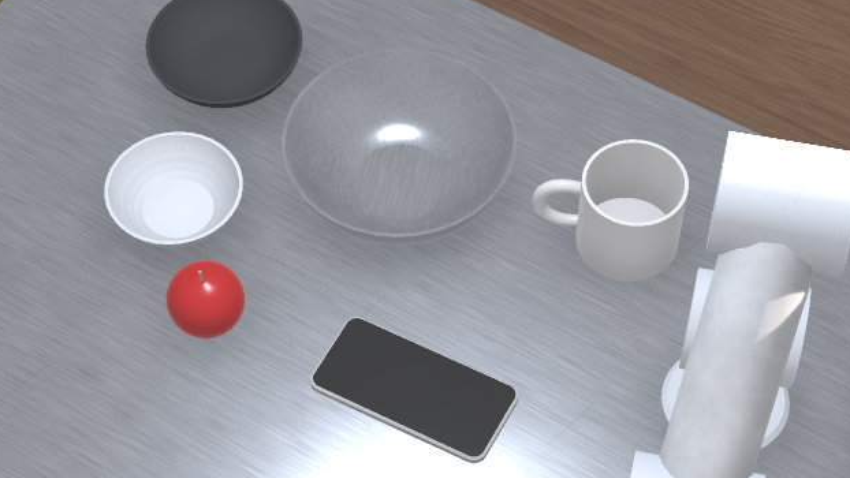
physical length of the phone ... 0.15 m.
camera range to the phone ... 1.43 m.
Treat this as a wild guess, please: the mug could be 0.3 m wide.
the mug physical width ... 0.1 m.
